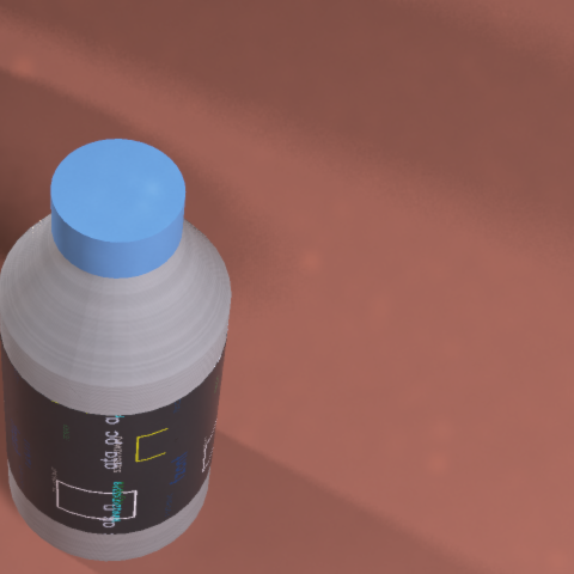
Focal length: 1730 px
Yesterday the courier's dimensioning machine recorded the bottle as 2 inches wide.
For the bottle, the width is 2 inches.
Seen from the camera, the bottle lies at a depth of 15 inches.
